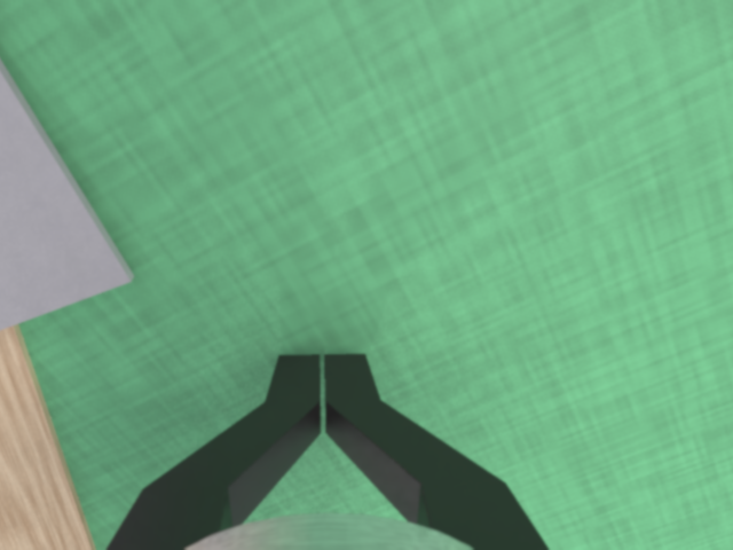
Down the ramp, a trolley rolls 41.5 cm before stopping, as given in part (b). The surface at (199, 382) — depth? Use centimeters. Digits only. 14
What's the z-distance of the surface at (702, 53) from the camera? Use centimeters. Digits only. 11.4
